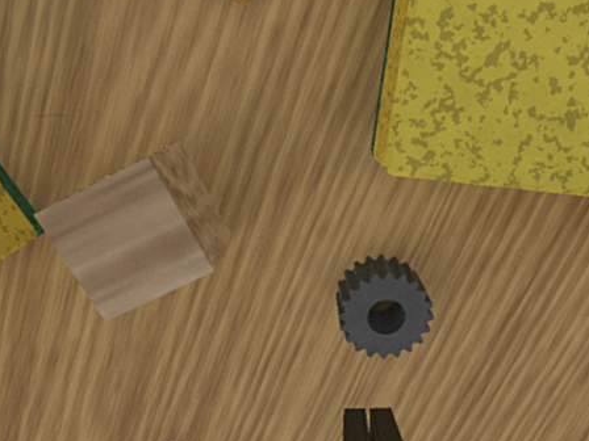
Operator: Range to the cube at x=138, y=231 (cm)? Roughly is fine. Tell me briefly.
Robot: The scene depth at the cube at x=138, y=231 is 15 cm.
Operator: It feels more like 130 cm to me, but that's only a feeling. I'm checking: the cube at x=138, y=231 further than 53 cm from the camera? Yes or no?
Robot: No
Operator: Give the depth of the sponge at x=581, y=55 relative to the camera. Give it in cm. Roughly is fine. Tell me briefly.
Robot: The sponge at x=581, y=55 sits 14 cm from the camera.
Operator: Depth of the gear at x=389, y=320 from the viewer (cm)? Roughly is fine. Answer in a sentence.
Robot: The range from the camera to the gear at x=389, y=320 is 19 cm.
